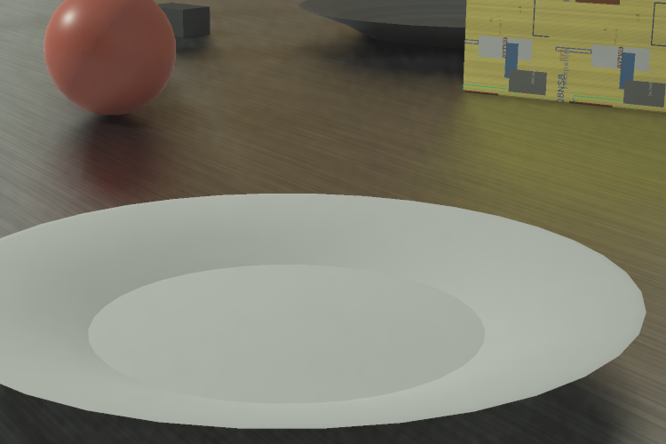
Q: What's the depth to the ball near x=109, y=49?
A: 62.1 cm.
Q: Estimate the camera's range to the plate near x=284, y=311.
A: 36.3 cm.
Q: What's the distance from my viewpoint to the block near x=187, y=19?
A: 95 cm.
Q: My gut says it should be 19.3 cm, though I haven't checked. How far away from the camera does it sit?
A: 95 cm.
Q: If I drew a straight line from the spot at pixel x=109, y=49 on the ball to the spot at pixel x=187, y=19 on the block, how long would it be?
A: 33.6 cm.
